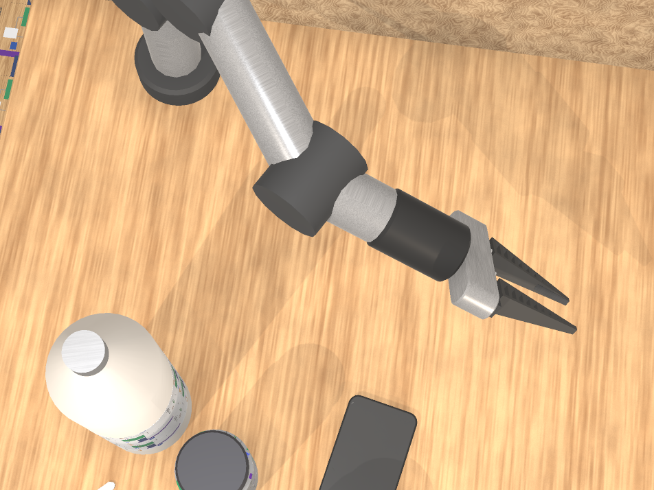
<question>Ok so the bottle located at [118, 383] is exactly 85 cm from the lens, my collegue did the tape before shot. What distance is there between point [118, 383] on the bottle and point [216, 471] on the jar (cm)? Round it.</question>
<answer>17 cm.</answer>
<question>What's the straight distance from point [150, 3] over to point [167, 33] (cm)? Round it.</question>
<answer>9 cm.</answer>
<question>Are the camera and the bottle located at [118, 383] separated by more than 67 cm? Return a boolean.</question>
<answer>True</answer>
